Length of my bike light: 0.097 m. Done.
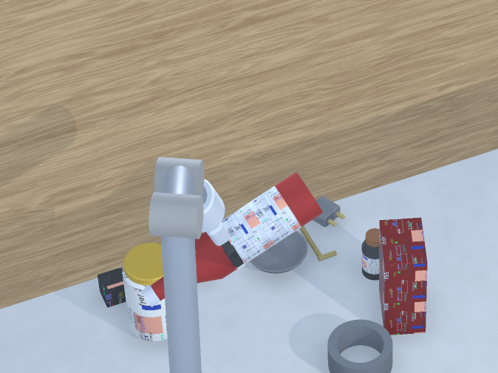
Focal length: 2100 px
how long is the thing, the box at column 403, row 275 Approximately 0.19 m.
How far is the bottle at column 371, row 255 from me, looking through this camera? I'd estimate 3.45 m.
